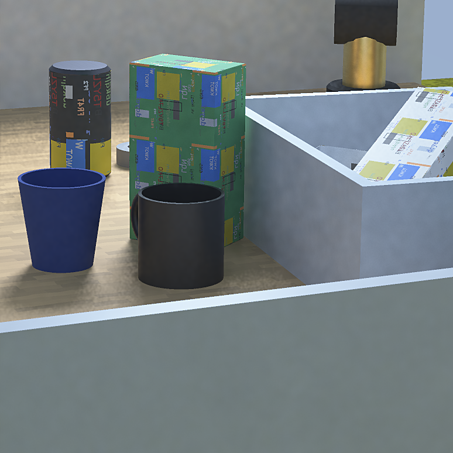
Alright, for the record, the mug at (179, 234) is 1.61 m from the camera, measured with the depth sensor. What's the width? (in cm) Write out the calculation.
Depth ≈ 161.0 cm (your figure)
Edge pixels: (136, 236), (223, 236)
Span in the image = 223 − 136 = 87 px
Focal length ≈ 1820 px
Physical span = depth × span in the image / focal length = 161.0 × 87 / 1820 = 7.7 cm
